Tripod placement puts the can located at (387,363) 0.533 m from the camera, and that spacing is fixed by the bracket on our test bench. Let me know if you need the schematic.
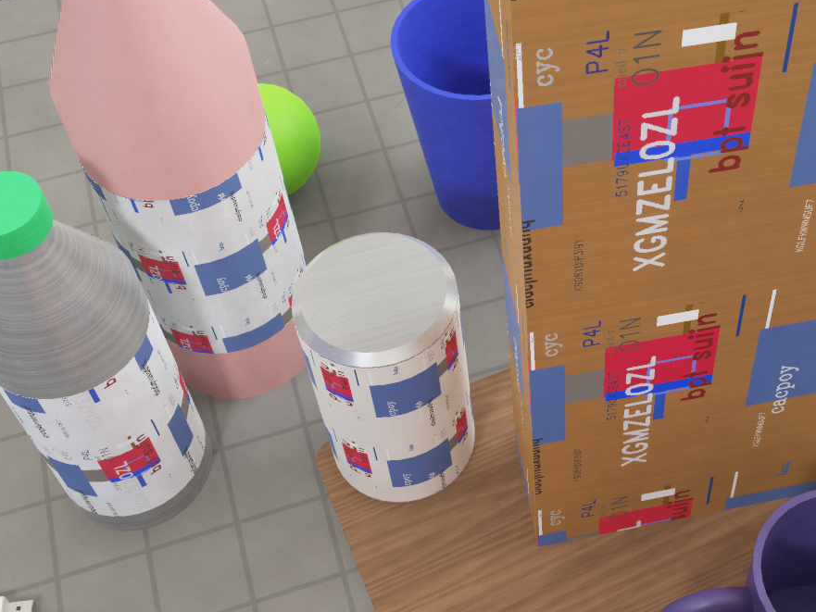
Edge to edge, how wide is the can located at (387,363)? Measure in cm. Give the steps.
Distance from the camera ≈ 53.3 cm (given)
Edge pixels: (314, 389), (464, 344)
Size in the image = √((464 − 314)² + (389 − 344)²) = 157 px
Focal length ≈ 1310 px
True size = distance from the camera × size in the image ÷ focal length = 53.3 × 157 ÷ 1310 = 6.4 cm
